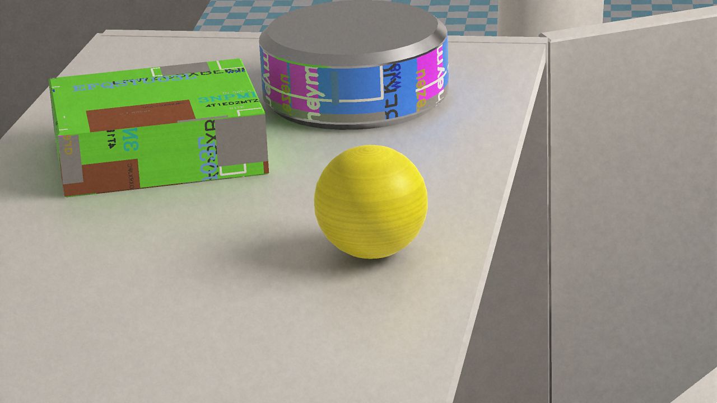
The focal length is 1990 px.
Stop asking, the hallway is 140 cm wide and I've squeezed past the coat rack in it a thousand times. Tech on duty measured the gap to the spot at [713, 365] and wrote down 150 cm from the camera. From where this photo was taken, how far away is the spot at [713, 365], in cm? 150
